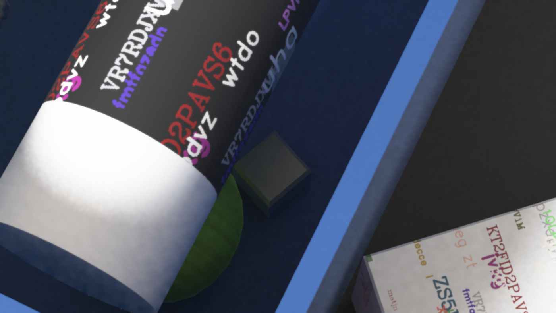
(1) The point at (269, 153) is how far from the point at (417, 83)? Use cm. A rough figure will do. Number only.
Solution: 15
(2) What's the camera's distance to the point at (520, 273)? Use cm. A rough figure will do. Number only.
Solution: 47
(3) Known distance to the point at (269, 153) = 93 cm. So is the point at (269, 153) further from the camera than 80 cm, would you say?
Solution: Yes
